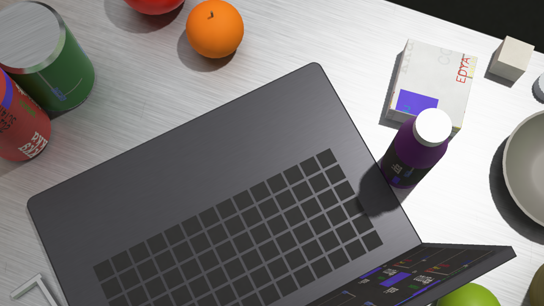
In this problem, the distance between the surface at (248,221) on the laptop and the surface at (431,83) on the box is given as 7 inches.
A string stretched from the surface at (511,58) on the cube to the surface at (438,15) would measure 18 inches.
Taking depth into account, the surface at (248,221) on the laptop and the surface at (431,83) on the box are 7 inches apart.
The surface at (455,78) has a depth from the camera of 20 inches.
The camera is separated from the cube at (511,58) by 20 inches.
